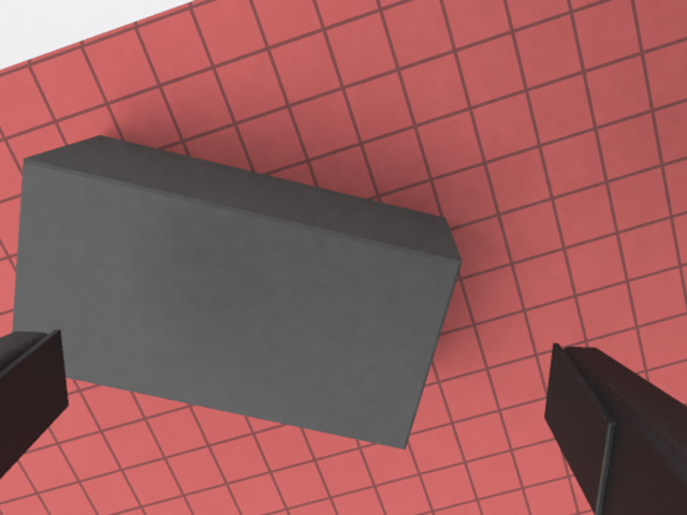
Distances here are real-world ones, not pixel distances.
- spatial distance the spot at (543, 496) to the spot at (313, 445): 0.082 m
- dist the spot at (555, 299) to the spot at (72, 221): 0.138 m
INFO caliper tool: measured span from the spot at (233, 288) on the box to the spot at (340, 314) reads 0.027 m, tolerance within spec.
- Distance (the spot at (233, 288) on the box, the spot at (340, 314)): 0.027 m
